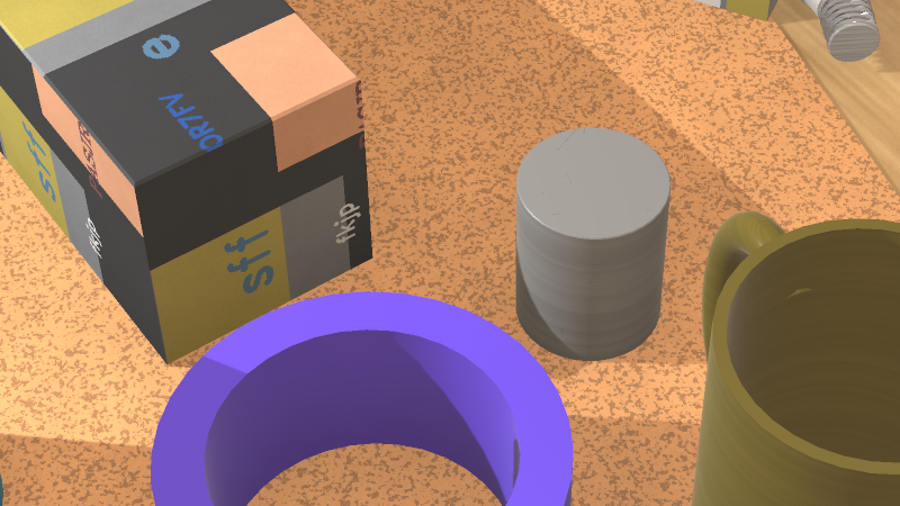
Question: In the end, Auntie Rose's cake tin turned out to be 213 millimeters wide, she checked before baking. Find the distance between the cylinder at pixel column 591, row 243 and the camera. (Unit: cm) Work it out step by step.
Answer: Real size: about 4.0 cm
Edge pixels: (517, 243), (665, 245)
Size in the image = sqrt((665 - 517)^2 + (245 - 243)^2) = 148 px
Focal length: about 2140 px
Depth = focal length * real size / size in the image = 2140 * 4.0 / 148 = 57.8 cm
